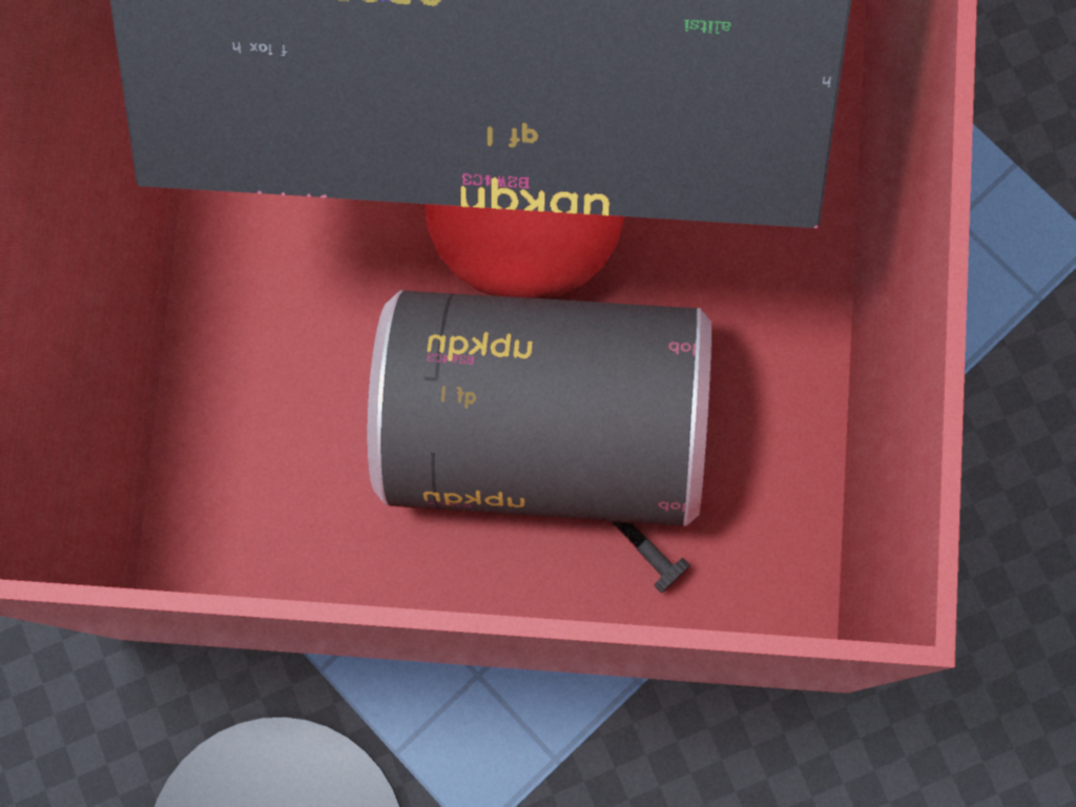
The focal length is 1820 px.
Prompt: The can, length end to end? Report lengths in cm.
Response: I'd say 11 cm.

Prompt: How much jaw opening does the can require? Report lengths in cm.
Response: That'd be about 7 cm.

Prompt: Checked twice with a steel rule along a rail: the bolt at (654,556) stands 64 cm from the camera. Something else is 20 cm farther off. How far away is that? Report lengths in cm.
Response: That comes to 84 cm.

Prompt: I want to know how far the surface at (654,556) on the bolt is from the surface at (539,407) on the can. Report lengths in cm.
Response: 8 cm

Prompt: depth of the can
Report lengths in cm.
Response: Depth: 59 cm.

